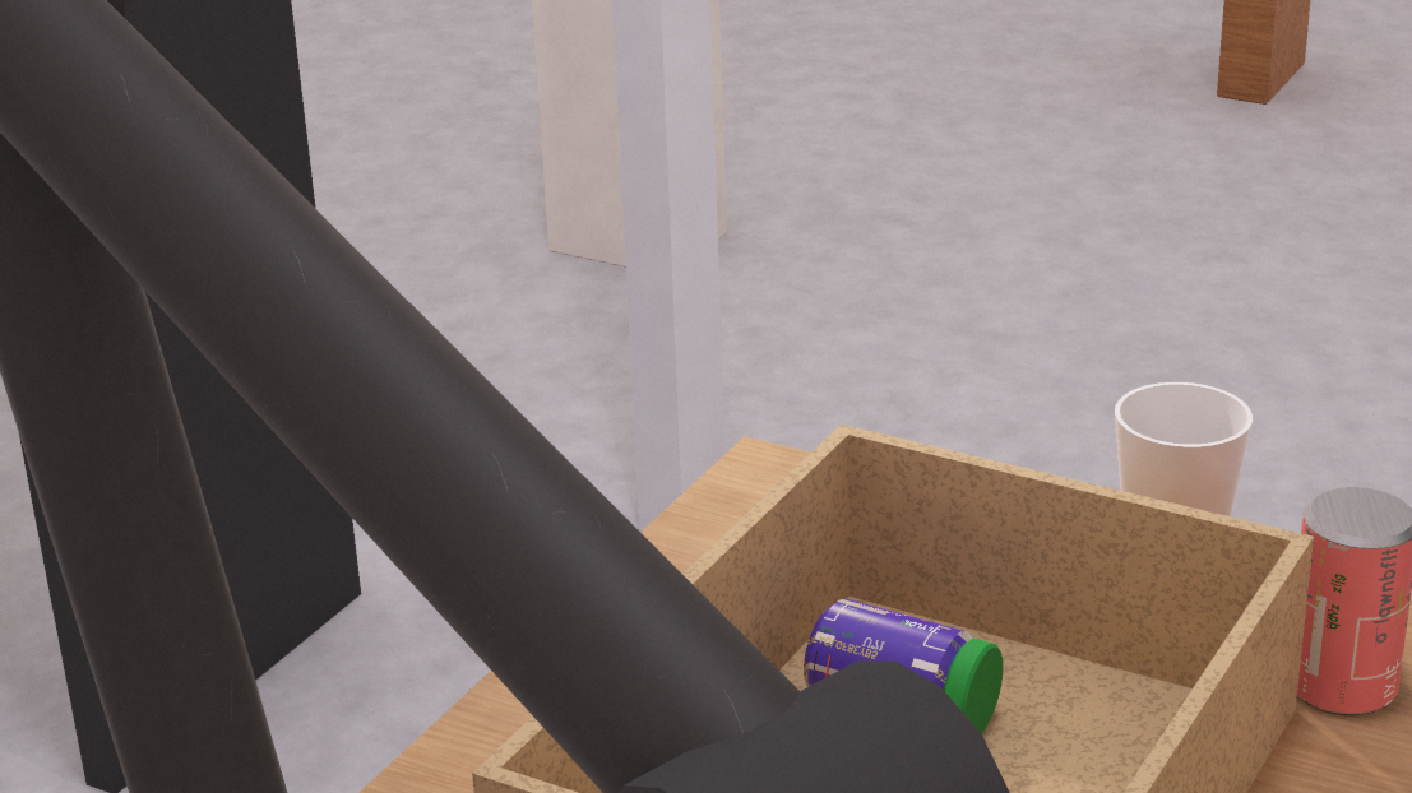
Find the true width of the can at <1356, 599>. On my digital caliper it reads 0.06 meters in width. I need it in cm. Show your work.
Actual size = 6.0 cm (your figure)
So the width is 6.0 cm.
